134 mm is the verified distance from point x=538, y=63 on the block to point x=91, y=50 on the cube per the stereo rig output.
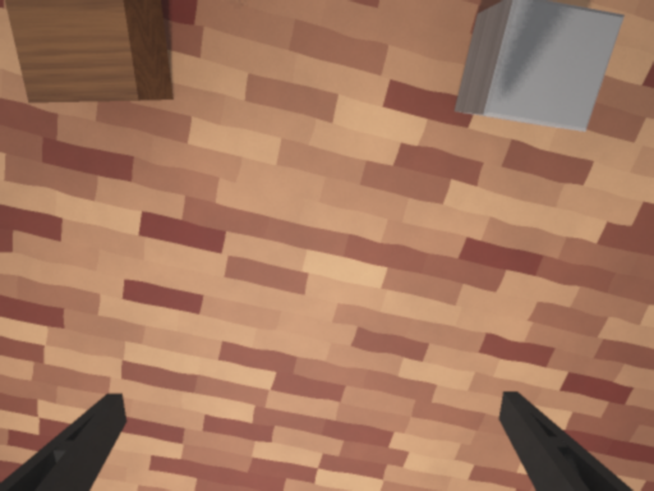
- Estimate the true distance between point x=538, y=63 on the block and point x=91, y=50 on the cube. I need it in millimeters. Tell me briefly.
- I get 134 mm.
